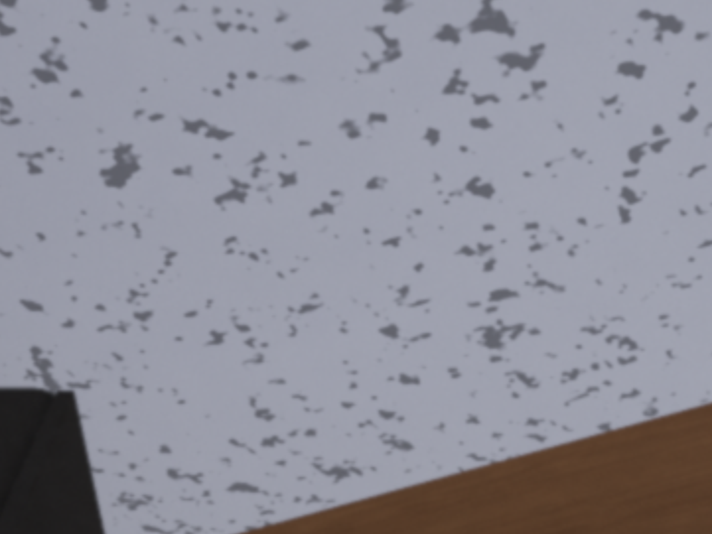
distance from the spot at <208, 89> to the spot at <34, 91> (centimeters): 4
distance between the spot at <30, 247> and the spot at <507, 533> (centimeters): 188
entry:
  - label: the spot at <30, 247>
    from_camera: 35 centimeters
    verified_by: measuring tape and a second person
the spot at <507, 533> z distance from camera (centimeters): 214
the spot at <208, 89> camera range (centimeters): 30
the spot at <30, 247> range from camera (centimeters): 35
